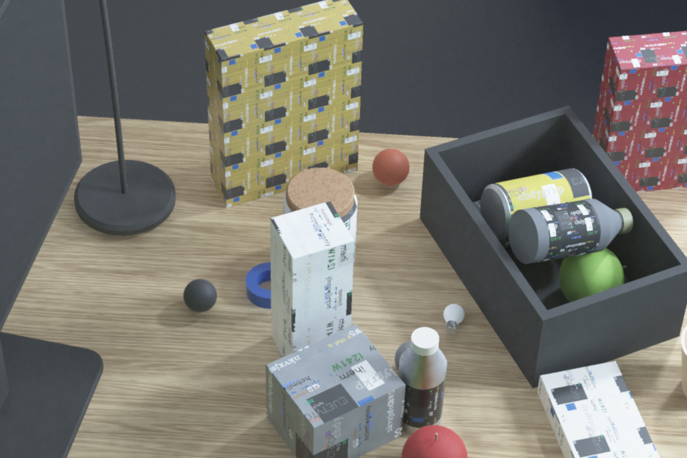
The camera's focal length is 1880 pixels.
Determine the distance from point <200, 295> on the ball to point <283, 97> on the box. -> 0.26 m
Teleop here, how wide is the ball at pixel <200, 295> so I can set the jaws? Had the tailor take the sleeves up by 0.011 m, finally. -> 0.04 m
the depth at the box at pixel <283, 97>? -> 2.26 m
